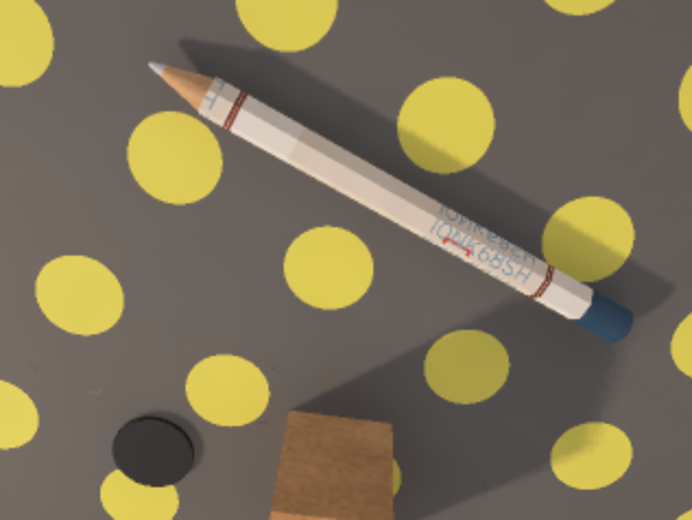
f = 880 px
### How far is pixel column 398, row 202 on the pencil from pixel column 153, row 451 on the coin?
90 mm.

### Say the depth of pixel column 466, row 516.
224 mm.

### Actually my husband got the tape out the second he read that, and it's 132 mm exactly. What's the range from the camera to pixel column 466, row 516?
132 mm.

